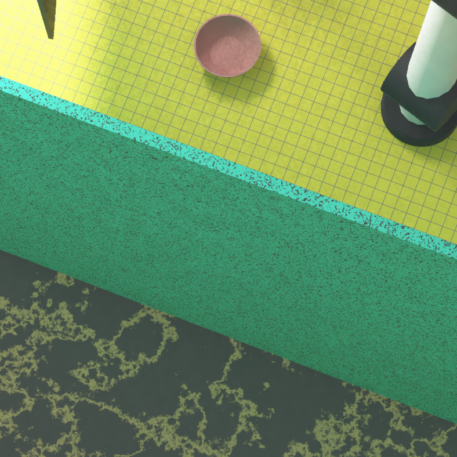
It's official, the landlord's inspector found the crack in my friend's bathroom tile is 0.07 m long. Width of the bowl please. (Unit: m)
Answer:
The bowl: about 0.11 m.
